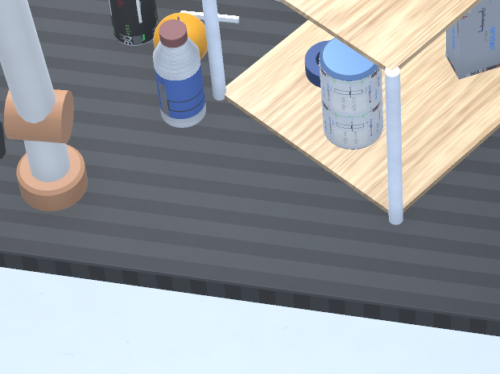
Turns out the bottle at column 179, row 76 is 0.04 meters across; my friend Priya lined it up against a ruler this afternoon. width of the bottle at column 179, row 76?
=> 0.04 meters wide.
